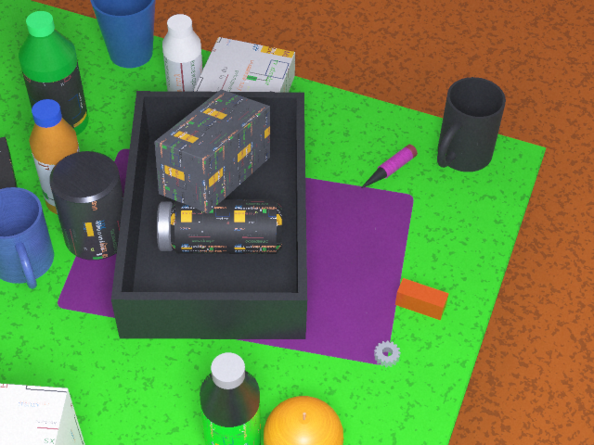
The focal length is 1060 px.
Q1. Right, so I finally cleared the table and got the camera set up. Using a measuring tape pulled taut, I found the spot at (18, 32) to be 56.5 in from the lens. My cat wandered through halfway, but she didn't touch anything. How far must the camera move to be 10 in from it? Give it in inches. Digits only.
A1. 46.5

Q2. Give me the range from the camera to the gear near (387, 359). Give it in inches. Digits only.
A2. 44

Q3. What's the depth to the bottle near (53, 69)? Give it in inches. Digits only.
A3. 48.2

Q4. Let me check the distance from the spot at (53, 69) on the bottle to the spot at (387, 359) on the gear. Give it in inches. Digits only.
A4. 20

